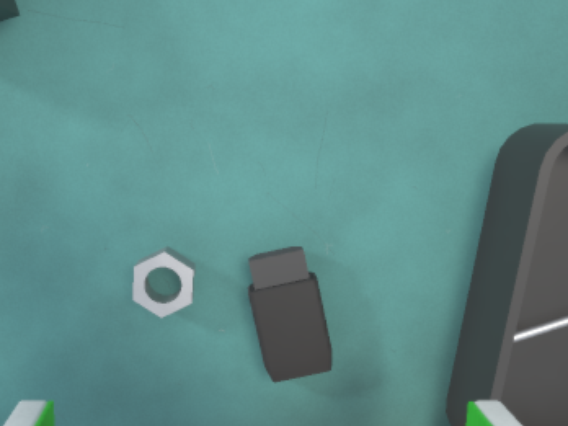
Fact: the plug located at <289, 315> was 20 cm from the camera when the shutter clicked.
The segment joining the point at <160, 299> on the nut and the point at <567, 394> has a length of 14 cm.
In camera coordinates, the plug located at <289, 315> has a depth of 20 cm.
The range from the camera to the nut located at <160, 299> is 20 cm.
